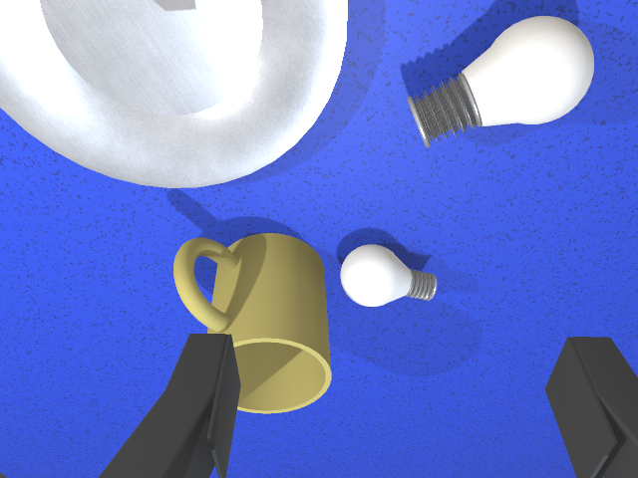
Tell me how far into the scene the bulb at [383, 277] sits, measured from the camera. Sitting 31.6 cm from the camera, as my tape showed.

Depth: 31.6 cm.

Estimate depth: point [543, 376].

45.4 cm.

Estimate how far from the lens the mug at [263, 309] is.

The camera is 28.6 cm from the mug at [263, 309].

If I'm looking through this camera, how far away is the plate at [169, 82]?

The camera is 26.2 cm from the plate at [169, 82].

